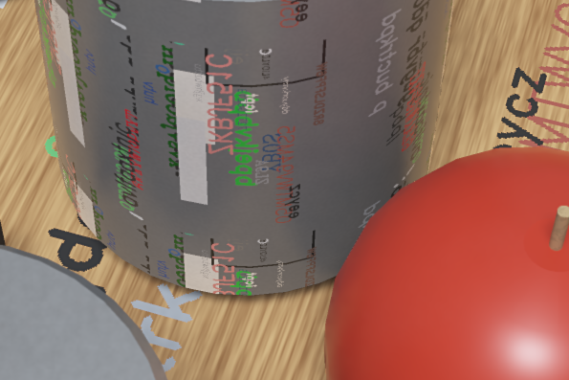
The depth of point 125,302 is 366mm.
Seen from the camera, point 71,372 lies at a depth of 243mm.
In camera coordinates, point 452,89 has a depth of 403mm.
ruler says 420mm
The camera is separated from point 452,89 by 420mm.
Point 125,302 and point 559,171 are 115mm apart.
